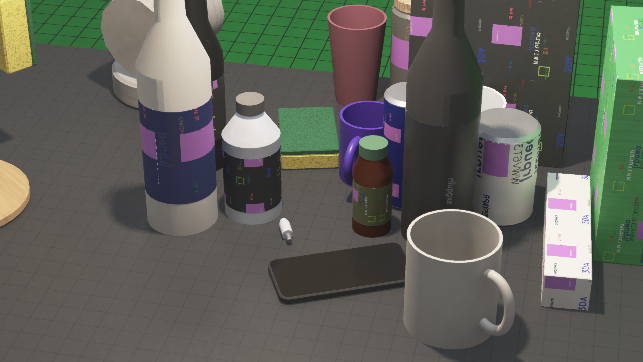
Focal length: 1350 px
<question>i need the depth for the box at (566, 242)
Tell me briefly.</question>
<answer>4.5 feet from the camera.</answer>
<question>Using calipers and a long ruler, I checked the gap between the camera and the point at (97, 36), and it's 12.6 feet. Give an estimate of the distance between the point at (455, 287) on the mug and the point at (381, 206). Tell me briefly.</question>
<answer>0.7 feet</answer>
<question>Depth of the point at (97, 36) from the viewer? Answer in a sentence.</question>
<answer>The camera is 12.6 feet from the point at (97, 36).</answer>
